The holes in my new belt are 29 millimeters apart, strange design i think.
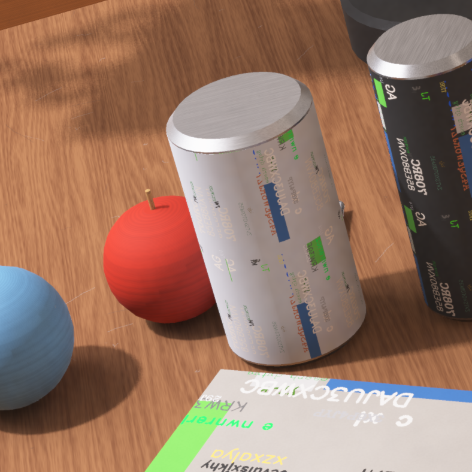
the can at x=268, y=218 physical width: 65 millimeters
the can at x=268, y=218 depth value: 1001 millimeters
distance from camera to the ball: 1028 millimeters
